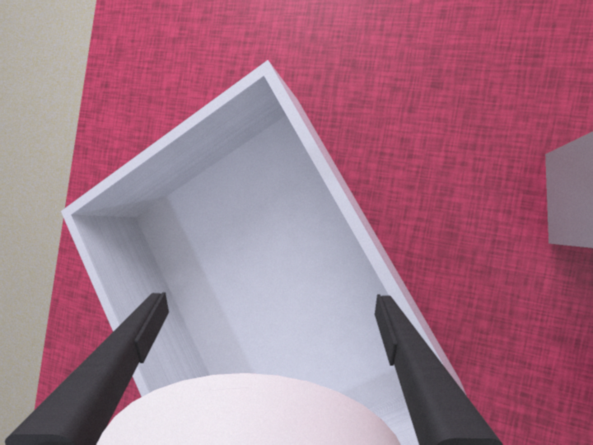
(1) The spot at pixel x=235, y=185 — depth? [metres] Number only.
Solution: 0.31
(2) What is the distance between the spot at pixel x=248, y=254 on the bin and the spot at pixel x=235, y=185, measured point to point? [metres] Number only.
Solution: 0.06
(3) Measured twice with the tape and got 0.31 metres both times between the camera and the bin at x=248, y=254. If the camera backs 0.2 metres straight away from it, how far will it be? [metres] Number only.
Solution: 0.51
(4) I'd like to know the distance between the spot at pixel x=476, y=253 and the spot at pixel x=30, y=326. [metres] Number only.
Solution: 1.79
